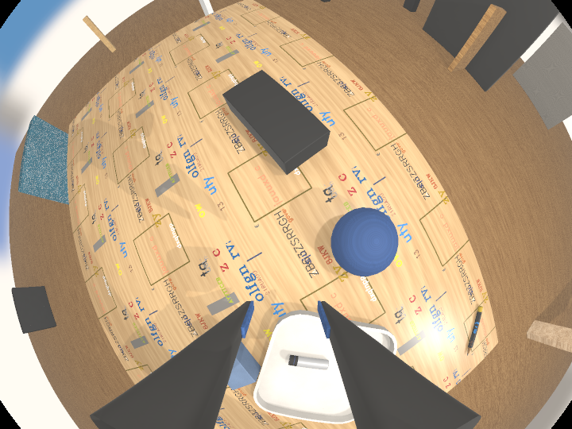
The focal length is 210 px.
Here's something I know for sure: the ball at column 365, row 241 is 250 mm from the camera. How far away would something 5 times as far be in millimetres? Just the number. 1250
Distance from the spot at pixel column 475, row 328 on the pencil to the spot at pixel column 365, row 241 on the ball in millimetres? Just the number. 390
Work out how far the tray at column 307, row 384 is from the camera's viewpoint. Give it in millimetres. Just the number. 310
